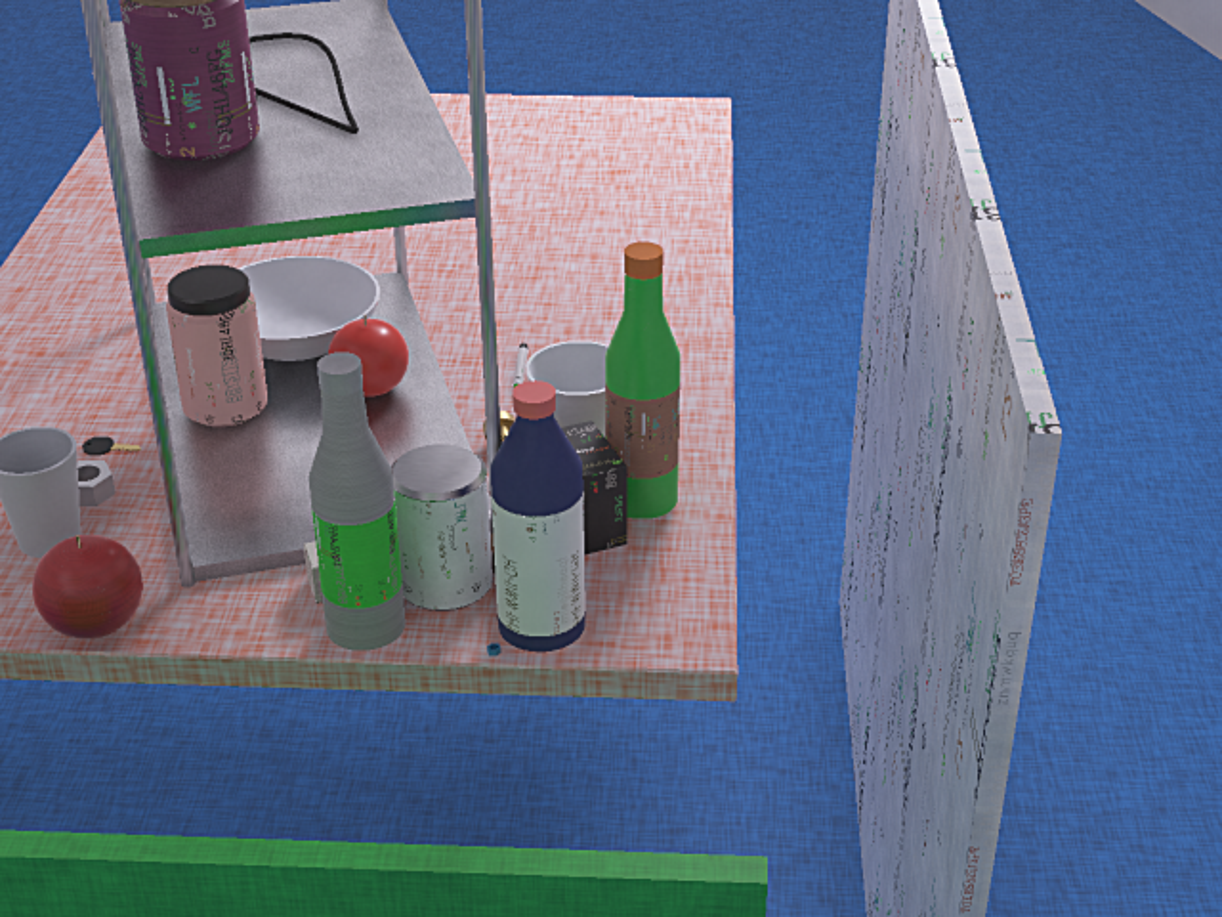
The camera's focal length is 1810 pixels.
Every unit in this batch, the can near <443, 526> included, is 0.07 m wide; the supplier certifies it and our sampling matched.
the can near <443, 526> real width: 0.07 m
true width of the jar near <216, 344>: 0.07 m
